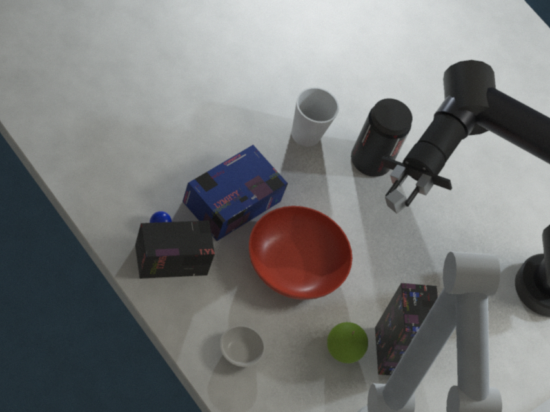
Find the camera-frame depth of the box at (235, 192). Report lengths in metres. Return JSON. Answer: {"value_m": 2.6}
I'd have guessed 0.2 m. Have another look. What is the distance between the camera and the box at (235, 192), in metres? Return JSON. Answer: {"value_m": 2.6}
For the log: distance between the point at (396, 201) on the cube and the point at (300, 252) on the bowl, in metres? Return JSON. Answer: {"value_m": 0.3}
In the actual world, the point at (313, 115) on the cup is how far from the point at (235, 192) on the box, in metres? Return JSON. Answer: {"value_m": 0.3}
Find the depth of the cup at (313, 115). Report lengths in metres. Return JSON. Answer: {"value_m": 2.7}
